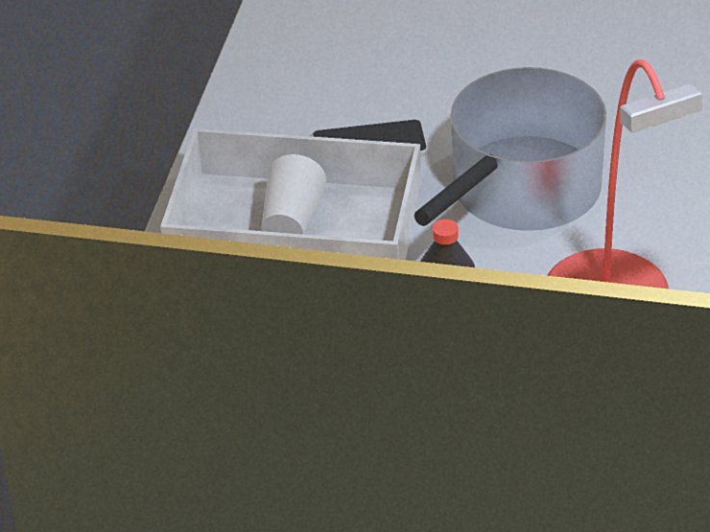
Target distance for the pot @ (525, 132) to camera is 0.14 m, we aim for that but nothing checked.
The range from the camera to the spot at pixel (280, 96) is 3.31 m.
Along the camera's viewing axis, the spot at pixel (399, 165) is 3.11 m out.
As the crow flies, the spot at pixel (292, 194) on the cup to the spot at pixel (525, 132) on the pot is 0.36 m.
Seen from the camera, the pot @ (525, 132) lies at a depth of 3.21 m.
